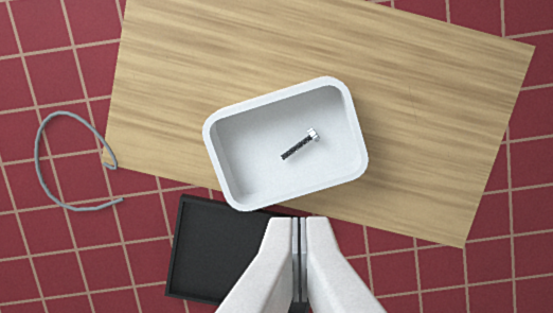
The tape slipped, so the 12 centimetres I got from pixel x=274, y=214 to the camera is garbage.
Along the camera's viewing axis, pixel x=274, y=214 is 42.7 centimetres out.
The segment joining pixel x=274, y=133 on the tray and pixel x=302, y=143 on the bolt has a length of 2.9 centimetres.
